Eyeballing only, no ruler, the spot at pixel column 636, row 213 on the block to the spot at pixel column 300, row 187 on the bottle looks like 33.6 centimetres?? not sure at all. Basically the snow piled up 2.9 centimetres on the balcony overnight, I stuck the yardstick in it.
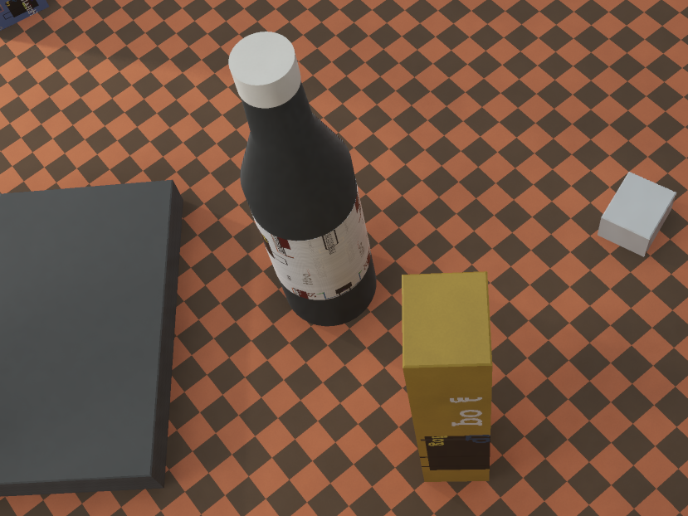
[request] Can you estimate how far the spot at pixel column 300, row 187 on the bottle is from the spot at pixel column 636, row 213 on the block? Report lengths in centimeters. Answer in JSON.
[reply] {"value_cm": 23.5}
